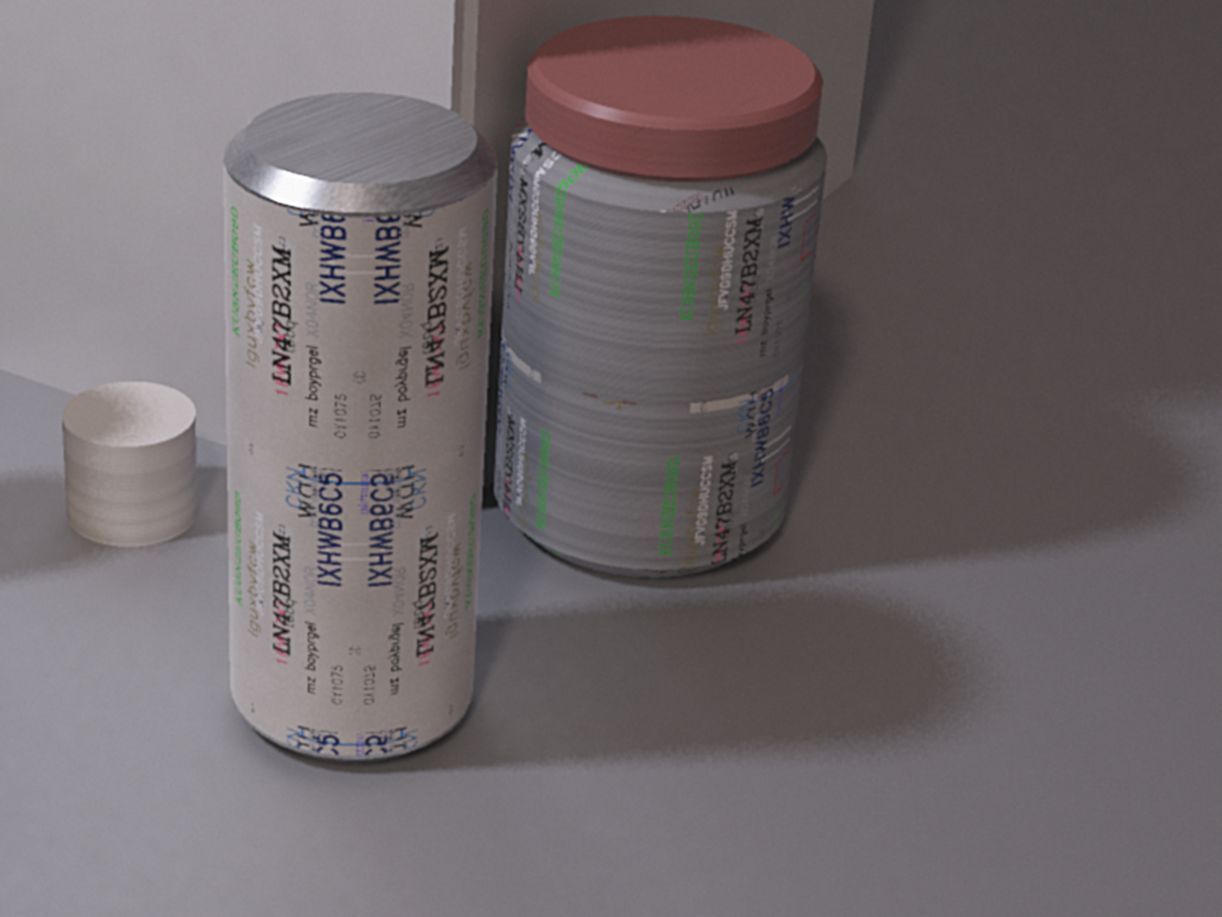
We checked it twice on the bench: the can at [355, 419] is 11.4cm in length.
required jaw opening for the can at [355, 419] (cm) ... 4.2
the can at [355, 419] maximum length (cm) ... 11.4
